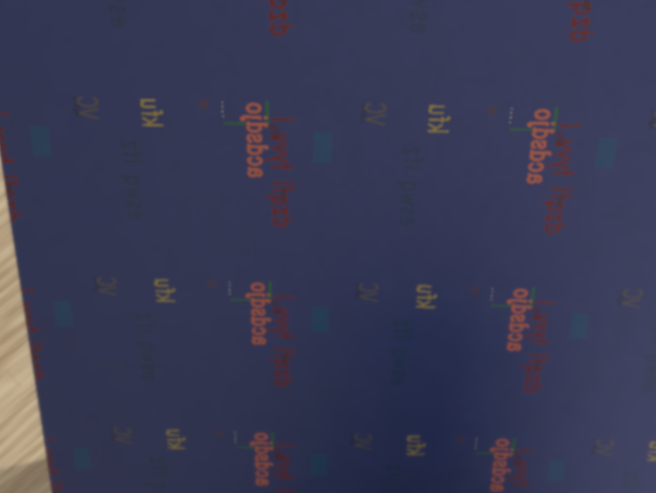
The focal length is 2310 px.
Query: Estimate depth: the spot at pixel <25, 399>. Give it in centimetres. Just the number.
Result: 80.9
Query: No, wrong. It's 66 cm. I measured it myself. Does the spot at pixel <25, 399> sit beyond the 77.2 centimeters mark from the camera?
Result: No.
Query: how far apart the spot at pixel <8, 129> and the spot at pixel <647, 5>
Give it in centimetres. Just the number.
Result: 13.5
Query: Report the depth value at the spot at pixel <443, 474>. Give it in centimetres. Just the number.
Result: 57.8
